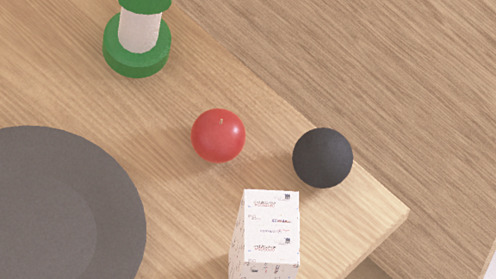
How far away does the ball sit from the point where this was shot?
3.18 m
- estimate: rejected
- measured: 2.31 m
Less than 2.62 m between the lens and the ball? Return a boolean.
true
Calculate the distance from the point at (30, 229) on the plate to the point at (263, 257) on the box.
0.23 m
